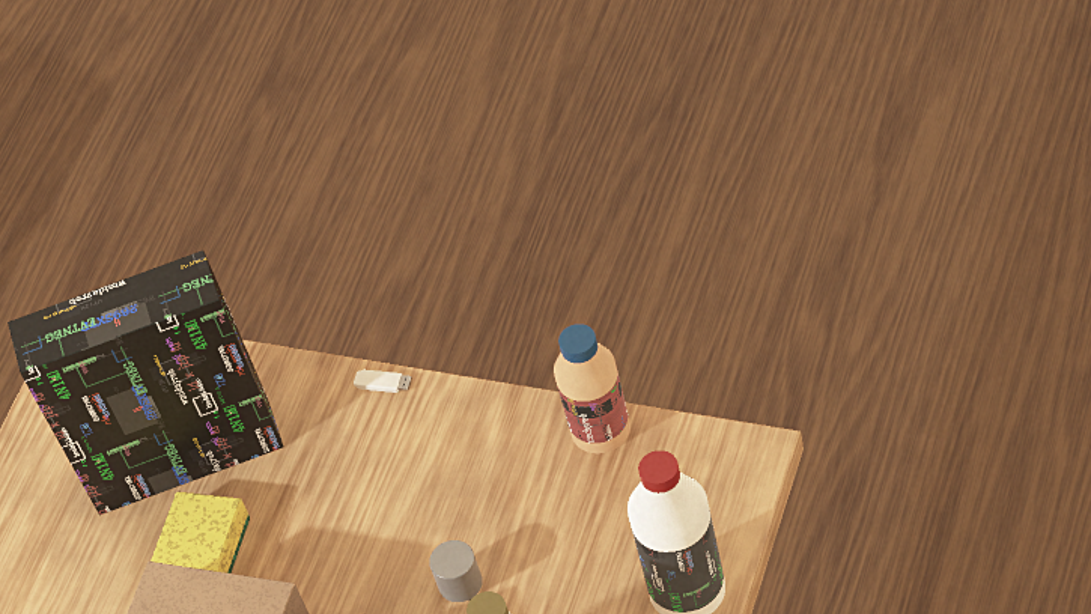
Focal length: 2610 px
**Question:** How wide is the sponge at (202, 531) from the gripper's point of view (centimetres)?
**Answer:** ~7 centimeters.

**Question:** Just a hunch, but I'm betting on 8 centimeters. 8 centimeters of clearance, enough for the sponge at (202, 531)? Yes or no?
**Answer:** Yes.

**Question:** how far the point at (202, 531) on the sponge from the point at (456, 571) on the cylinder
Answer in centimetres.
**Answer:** ~23 centimeters.

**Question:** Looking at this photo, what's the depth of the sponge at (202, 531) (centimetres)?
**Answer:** ~219 centimeters.

